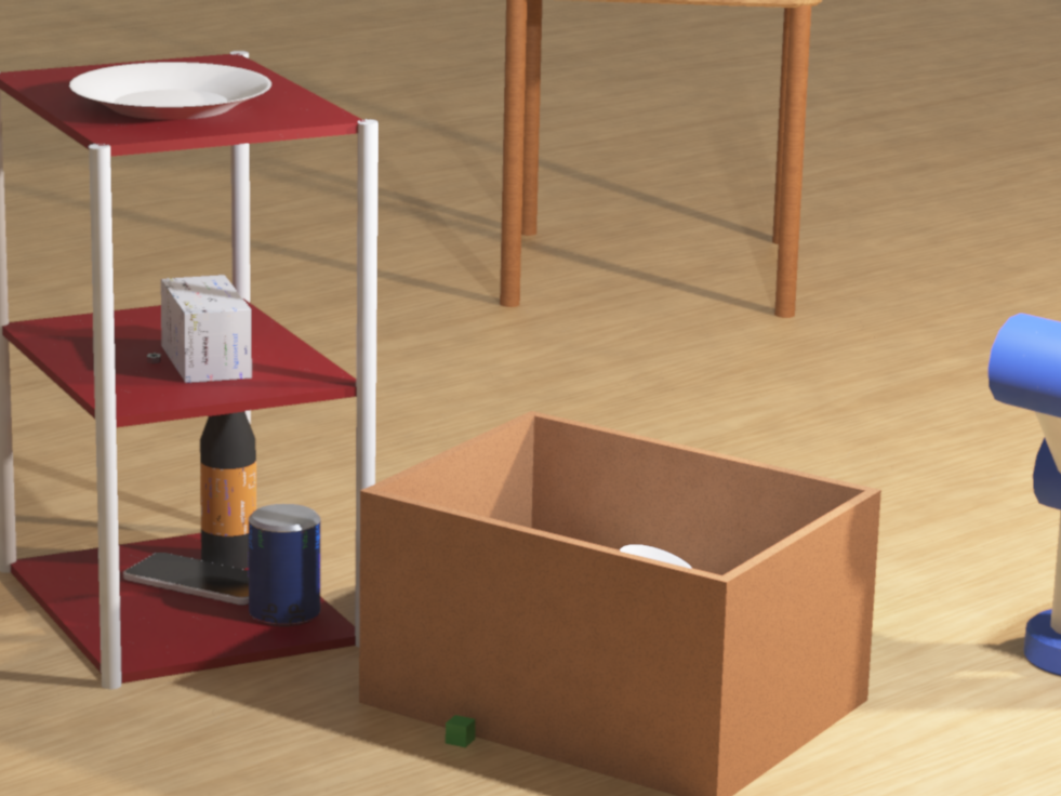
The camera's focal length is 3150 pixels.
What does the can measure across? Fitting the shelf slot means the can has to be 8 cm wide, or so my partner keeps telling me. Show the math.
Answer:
Depth ≈ 321.1 cm
Opposite edges: (249, 565), (319, 565)
Span in the image = 319 − 249 = 70 px
True span = depth × span in the image / focal length = 321.1 × 70 / 3150 = 7.1 cm
